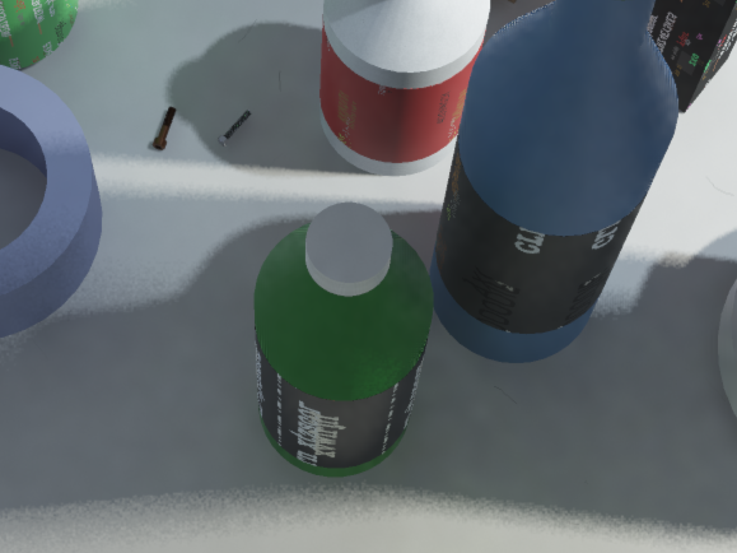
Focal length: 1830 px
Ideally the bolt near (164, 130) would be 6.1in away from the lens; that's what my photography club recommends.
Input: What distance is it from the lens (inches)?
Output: 33.3in
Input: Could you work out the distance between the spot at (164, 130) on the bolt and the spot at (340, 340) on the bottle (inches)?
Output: 8.8in
